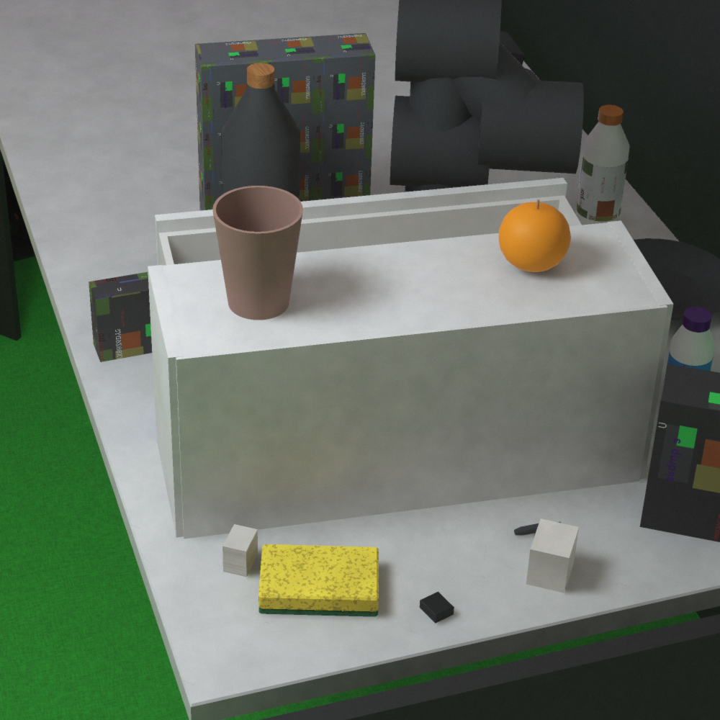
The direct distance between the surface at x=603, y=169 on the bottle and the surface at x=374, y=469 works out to 0.63 metres.
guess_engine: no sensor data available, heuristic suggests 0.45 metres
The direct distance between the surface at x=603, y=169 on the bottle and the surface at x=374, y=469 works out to 0.63 metres.
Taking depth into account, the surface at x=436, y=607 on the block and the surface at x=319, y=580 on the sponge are 0.12 metres apart.
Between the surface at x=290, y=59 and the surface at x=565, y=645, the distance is 1.13 metres.
